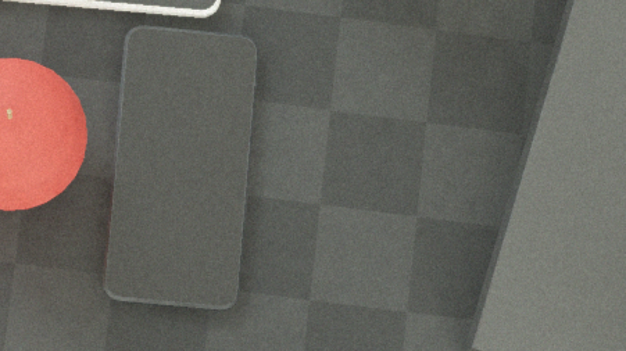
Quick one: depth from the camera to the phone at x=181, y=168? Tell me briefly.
About 1.31 m.
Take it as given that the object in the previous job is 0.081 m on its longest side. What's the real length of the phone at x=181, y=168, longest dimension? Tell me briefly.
0.15 m end to end.
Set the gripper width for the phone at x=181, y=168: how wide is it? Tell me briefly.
My estimate is 0.07 m.
